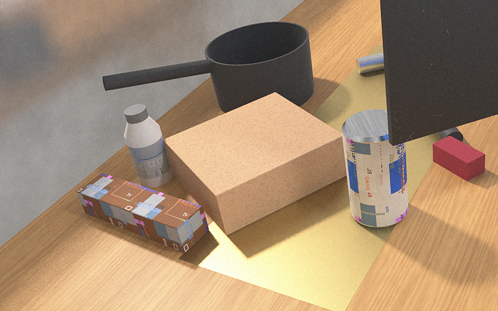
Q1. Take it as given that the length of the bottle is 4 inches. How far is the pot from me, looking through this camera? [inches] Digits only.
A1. 30.3

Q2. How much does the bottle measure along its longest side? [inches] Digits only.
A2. 4

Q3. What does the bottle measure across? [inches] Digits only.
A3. 1.6

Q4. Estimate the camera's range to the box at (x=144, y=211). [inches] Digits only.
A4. 24.1

